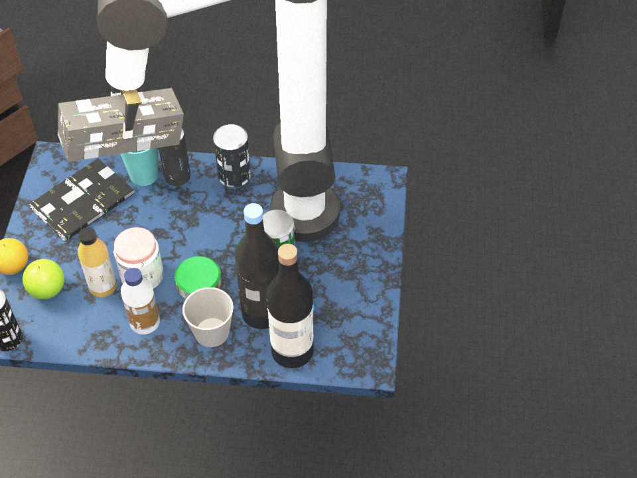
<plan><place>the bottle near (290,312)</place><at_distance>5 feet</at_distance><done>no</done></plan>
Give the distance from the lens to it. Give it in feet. 6 feet
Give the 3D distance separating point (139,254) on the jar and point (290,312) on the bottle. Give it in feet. 1 foot
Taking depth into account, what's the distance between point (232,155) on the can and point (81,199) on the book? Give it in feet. 1 foot
